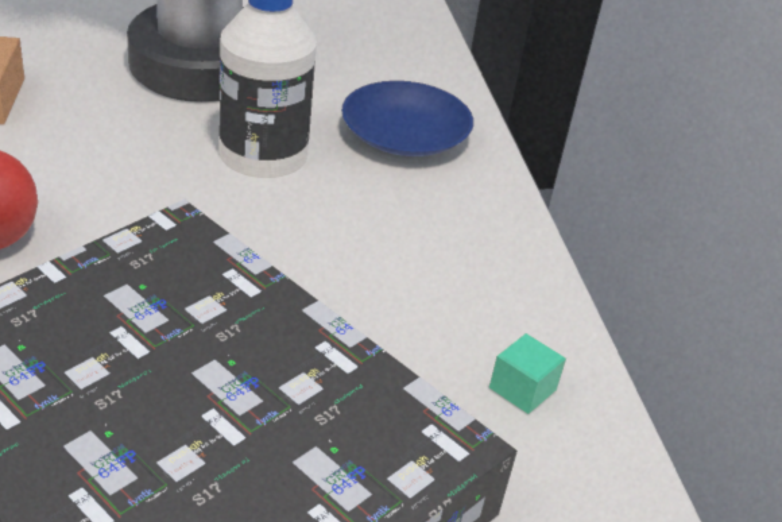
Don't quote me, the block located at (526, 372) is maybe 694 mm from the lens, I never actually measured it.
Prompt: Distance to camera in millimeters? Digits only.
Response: 604

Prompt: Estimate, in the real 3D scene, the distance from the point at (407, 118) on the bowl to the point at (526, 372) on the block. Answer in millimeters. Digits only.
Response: 302

